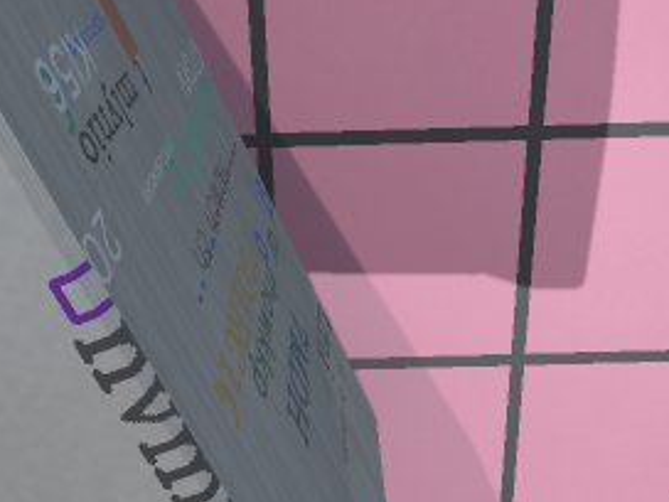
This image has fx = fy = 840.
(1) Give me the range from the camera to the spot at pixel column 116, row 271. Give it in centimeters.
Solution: 4.7
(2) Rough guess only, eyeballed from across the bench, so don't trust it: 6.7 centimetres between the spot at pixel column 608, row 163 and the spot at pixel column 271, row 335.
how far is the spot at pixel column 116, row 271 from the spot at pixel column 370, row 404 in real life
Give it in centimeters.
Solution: 6.5
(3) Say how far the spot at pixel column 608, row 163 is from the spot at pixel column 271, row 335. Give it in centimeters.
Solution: 4.4
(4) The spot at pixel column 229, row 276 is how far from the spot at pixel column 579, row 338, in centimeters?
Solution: 5.3
